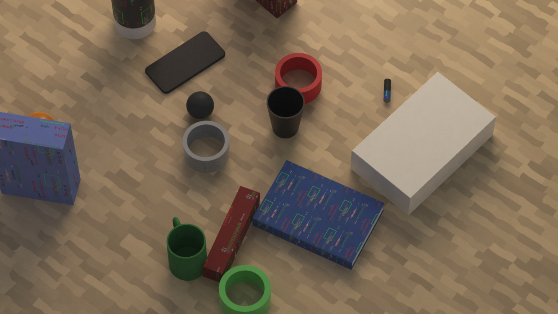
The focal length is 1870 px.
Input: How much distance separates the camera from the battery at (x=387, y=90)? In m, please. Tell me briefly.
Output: The distance from the camera to the battery at (x=387, y=90) is 3.8m.
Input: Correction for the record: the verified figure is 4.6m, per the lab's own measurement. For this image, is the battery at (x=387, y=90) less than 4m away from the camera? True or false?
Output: false
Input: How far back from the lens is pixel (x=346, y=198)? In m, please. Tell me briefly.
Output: The distance from the camera to pixel (x=346, y=198) is 4.4m.
